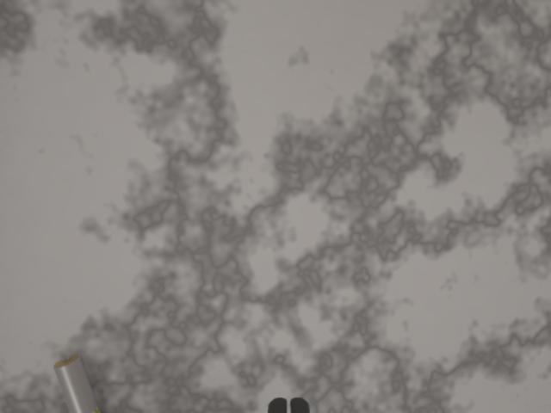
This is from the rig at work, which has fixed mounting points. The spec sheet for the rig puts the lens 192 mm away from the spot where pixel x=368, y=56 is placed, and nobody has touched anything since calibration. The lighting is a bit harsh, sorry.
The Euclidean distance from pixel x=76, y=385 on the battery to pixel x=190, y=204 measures 76 mm.
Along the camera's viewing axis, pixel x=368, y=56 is 192 mm out.
